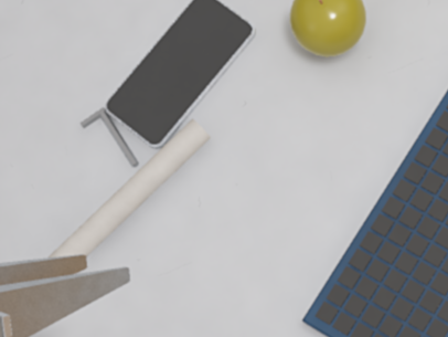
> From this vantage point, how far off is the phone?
About 1.37 metres.
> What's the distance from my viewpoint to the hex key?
Close to 1.37 metres.
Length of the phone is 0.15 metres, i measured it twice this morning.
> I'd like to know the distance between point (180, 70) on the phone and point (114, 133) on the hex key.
0.09 metres
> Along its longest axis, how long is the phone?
0.15 metres end to end.
